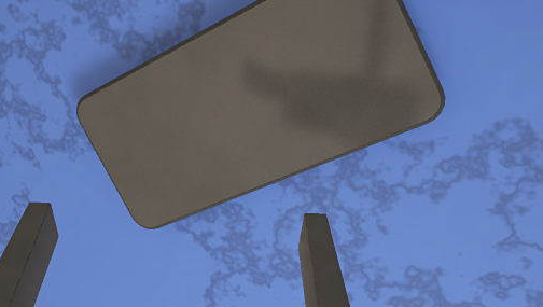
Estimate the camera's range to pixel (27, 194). 10.6 in
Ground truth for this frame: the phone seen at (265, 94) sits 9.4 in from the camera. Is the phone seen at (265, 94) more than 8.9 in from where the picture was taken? yes
